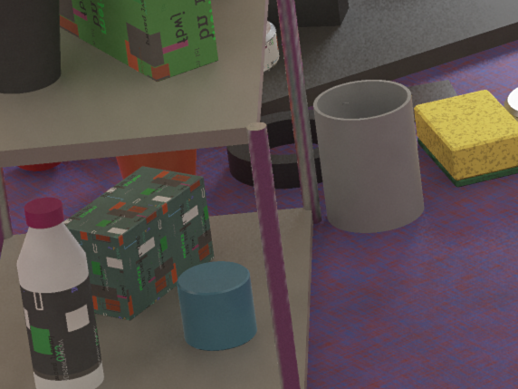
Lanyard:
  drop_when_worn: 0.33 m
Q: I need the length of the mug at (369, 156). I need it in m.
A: About 0.13 m
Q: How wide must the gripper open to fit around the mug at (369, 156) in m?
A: About 0.08 m
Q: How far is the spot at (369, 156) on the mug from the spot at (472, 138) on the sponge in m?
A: About 0.13 m
